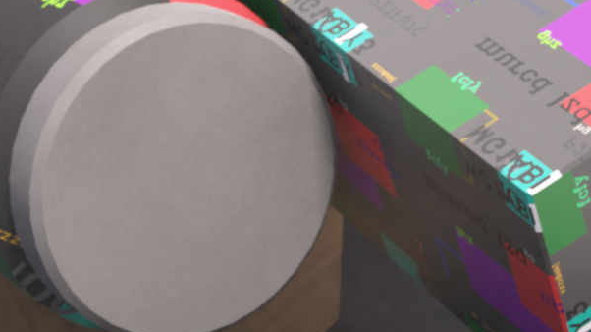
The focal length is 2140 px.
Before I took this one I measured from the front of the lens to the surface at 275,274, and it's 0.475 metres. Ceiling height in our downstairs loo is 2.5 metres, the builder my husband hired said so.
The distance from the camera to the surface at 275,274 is 0.475 metres.
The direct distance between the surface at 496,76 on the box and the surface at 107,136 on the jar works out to 0.082 metres.
